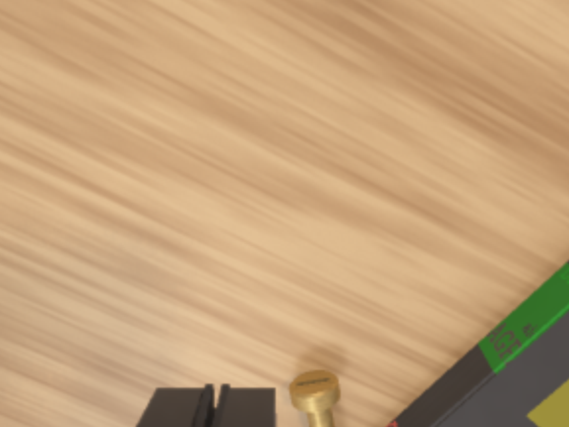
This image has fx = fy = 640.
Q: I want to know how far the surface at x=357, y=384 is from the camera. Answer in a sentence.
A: Along the camera's viewing axis, the surface at x=357, y=384 is 0.197 m out.
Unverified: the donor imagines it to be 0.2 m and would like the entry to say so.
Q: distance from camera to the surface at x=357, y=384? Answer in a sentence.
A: The z-distance from the camera to the surface at x=357, y=384 is 0.197 m.
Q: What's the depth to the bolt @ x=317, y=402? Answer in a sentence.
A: In camera coordinates, the bolt @ x=317, y=402 has a depth of 0.182 m.
